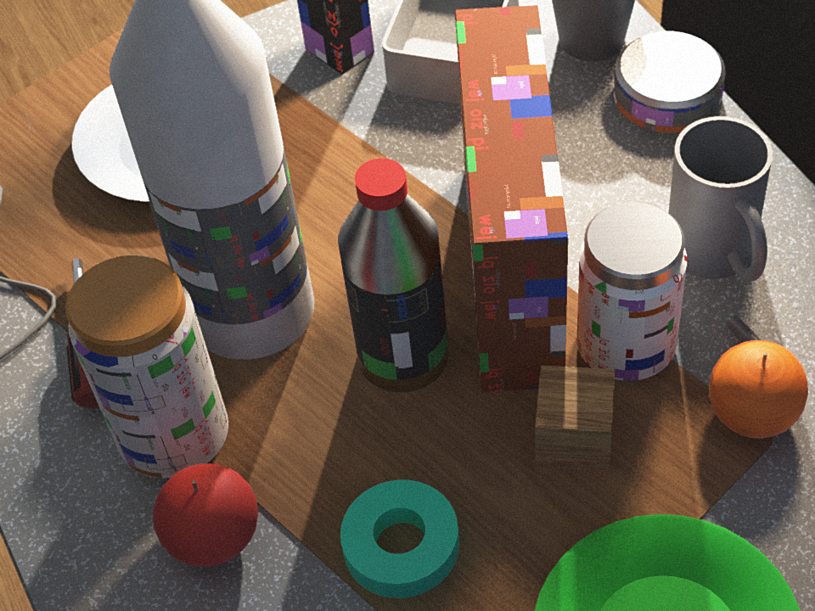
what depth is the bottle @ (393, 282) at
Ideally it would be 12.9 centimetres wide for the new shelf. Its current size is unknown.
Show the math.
True size ≈ 5.9 cm
Edges: (345, 282), (441, 268)
Apparent size = √((441 − 345)² + (282 − 268)²) = 97 px
Focal length ≈ 1460 px
Depth = focal length × true size ÷ apparent size = 1460 × 5.9 ÷ 97 = 88.8 cm
